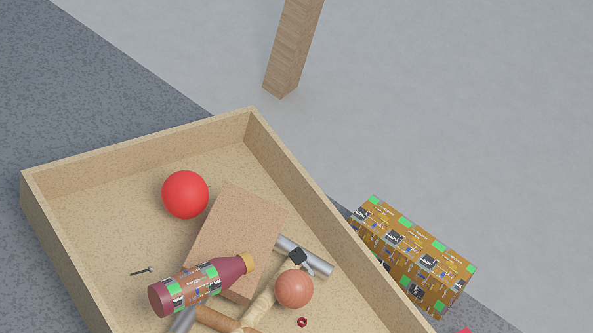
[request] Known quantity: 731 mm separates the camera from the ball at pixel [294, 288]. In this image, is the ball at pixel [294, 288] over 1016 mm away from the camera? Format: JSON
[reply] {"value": false}
